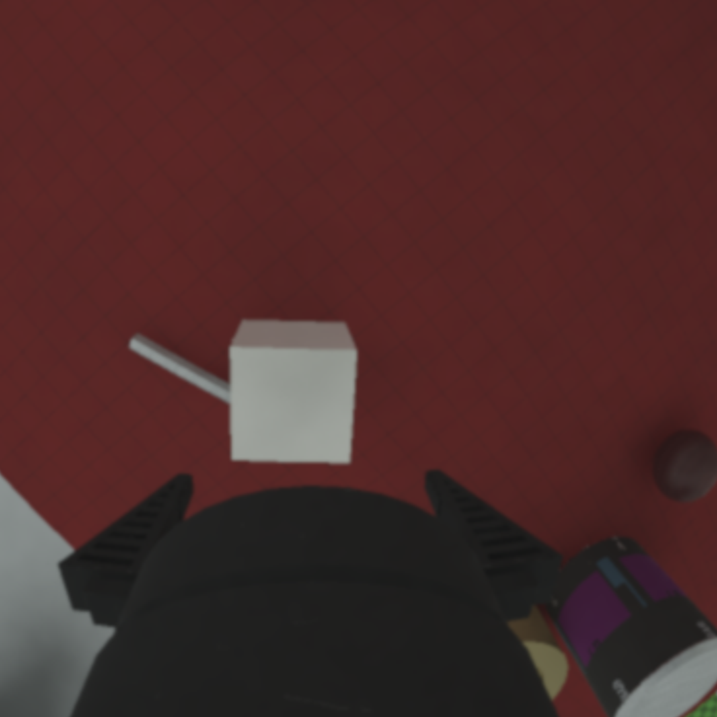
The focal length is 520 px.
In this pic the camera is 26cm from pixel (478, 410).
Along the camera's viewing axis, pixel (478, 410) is 26cm out.
